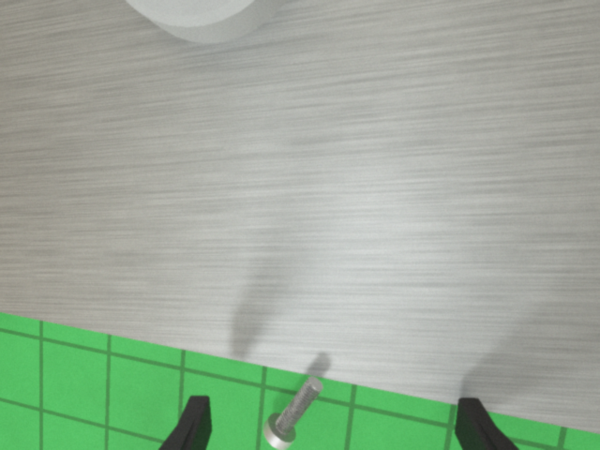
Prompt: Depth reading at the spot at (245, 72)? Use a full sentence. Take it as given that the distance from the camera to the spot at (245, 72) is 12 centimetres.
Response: The distance from the camera to the spot at (245, 72) is 12 centimetres.

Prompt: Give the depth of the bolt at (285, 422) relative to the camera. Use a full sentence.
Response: The range from the camera to the bolt at (285, 422) is 12.1 centimetres.

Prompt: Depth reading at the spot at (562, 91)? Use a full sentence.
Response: The distance between the lens and the spot at (562, 91) is 10.2 centimetres.

